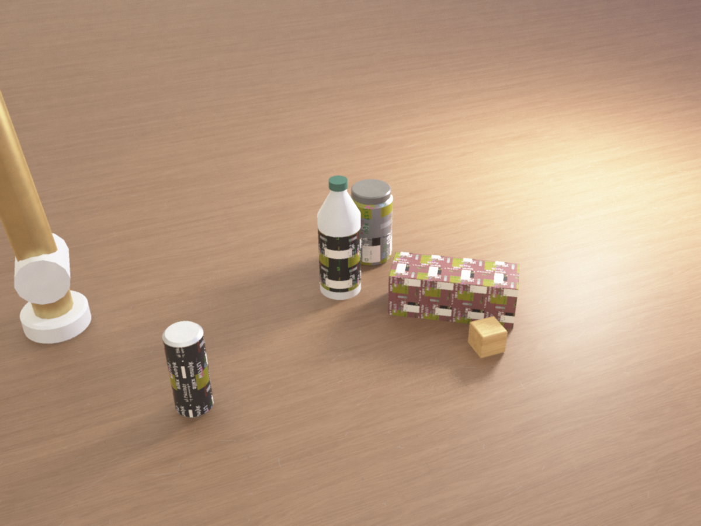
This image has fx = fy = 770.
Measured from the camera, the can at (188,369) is 1.01 m away.
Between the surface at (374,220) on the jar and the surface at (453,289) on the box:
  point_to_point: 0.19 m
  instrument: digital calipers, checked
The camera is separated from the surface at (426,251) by 1.35 m.
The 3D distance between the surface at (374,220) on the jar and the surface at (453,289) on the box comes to 0.19 m.
